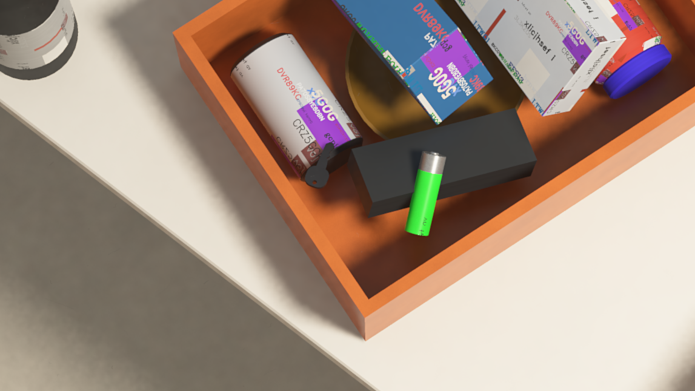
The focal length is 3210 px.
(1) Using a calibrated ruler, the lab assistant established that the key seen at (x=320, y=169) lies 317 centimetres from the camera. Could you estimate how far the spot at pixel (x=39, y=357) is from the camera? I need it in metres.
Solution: 4.03 m
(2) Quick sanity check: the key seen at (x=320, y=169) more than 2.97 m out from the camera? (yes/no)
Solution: yes
